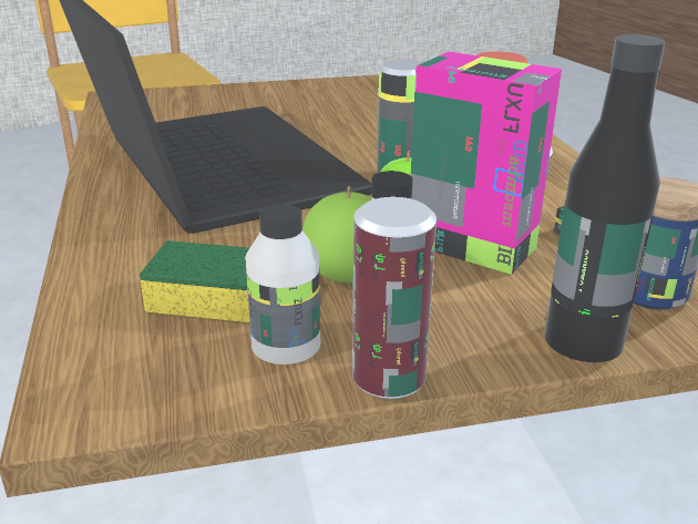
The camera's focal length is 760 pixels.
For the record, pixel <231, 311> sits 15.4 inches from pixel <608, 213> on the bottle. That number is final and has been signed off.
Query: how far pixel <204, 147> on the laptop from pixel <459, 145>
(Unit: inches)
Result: roughly 19.8 inches
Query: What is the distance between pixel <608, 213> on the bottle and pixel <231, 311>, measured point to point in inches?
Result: 15.4 inches
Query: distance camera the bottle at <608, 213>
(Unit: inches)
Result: roughly 26.7 inches
